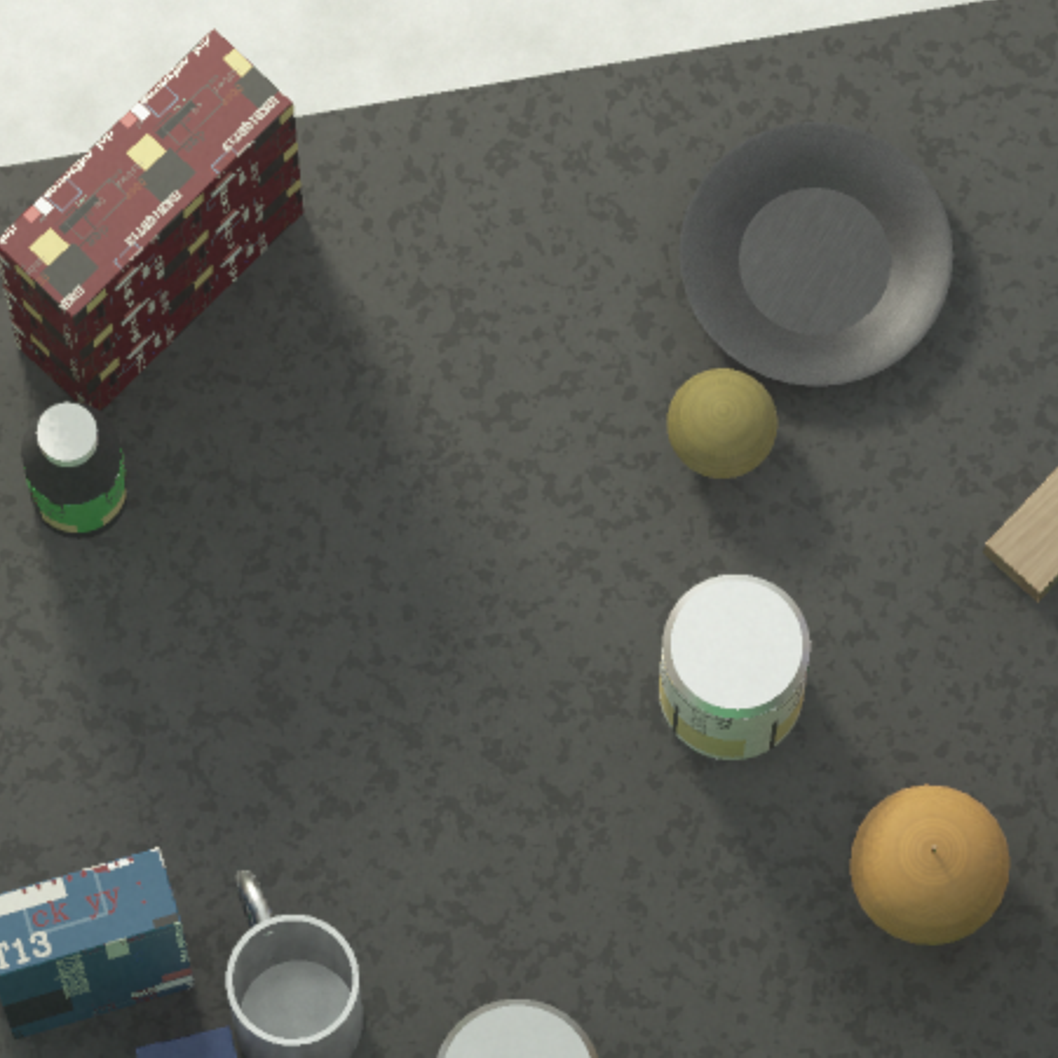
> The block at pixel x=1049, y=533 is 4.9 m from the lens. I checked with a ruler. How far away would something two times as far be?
9.8 m
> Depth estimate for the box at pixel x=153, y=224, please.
around 4.7 m
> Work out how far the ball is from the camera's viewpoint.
around 4.9 m
